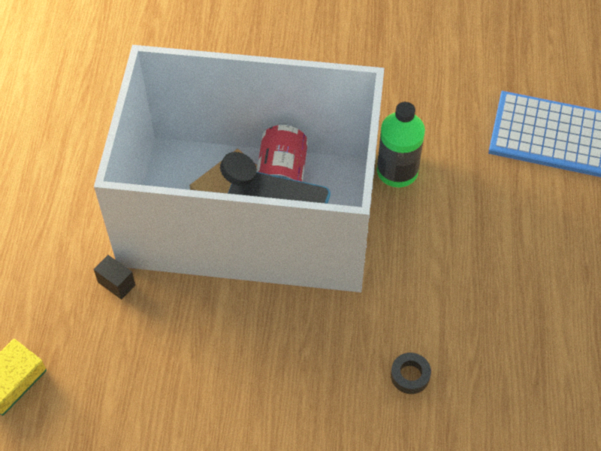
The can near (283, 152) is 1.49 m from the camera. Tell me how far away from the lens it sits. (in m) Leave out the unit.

1.49

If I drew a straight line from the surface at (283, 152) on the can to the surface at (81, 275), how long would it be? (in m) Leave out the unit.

0.33

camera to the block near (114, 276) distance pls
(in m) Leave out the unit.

1.44

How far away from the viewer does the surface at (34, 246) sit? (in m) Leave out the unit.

1.51

